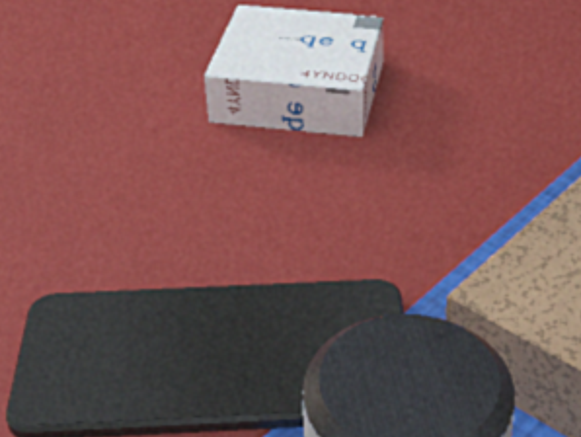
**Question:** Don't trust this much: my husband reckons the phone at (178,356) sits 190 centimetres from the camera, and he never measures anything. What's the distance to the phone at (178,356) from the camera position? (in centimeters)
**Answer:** 47.8 centimetres

